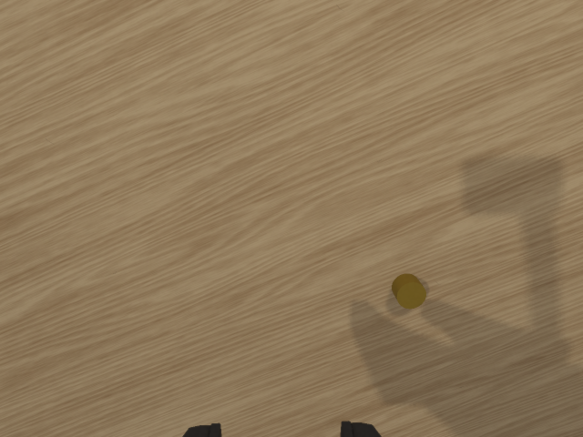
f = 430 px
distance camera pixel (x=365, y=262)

0.24 m.

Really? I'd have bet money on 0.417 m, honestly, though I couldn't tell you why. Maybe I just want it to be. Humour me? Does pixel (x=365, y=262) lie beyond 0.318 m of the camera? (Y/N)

N.

